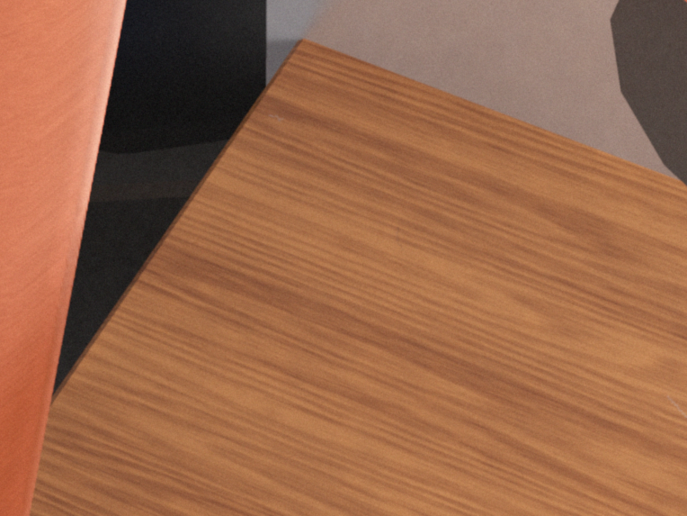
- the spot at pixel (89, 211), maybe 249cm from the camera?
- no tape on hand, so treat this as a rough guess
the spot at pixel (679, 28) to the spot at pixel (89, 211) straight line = 157cm
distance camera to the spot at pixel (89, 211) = 206cm
